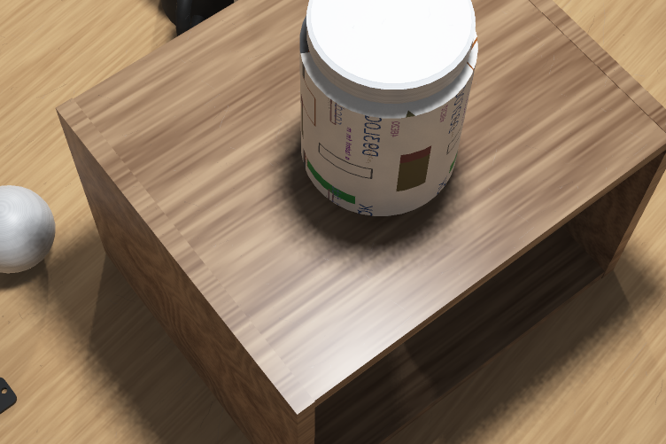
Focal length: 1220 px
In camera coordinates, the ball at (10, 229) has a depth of 77 cm.
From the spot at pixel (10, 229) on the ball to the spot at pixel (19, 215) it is 1 cm.
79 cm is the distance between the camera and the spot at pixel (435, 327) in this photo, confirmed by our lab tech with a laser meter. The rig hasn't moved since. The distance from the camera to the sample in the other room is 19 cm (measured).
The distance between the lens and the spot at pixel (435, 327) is 79 cm.
